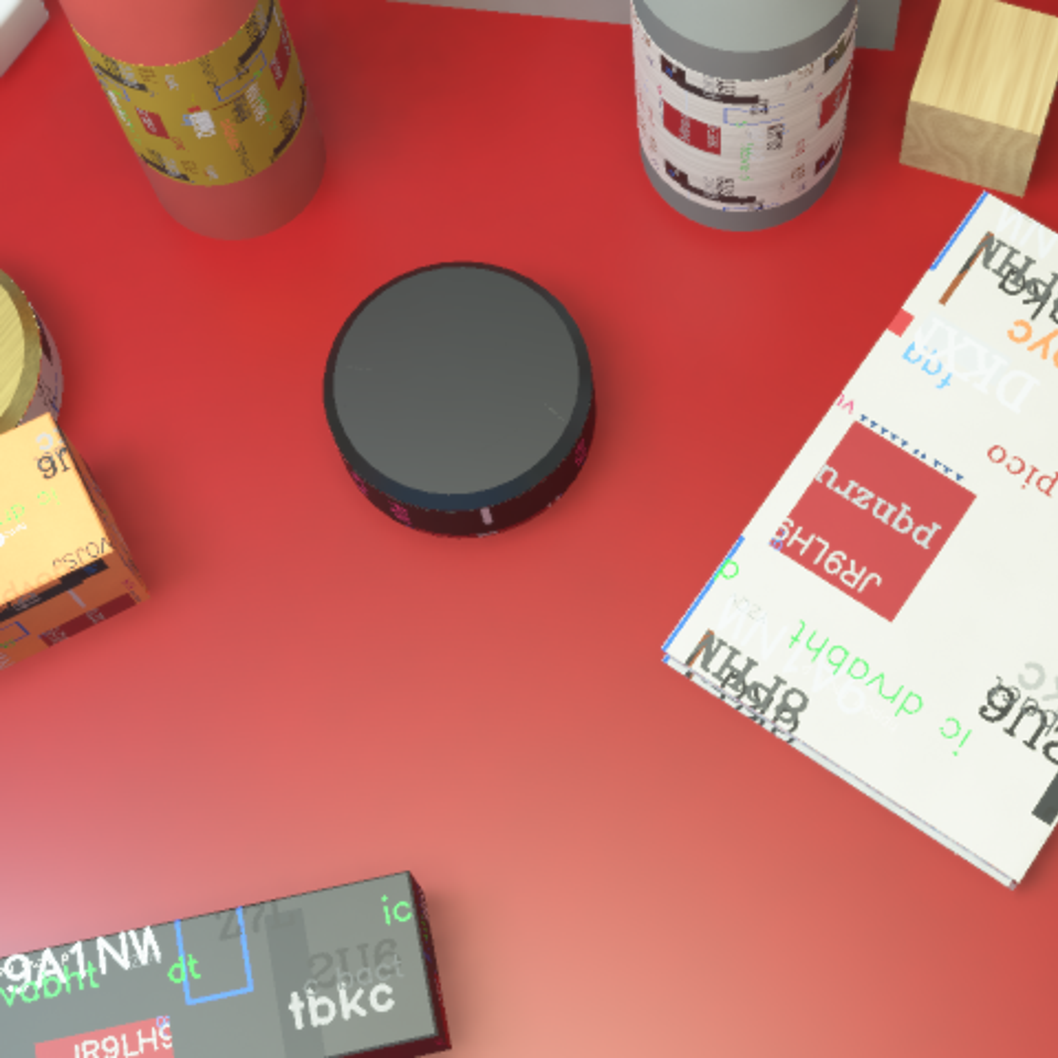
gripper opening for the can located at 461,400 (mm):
83
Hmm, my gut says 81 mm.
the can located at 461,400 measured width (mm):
83
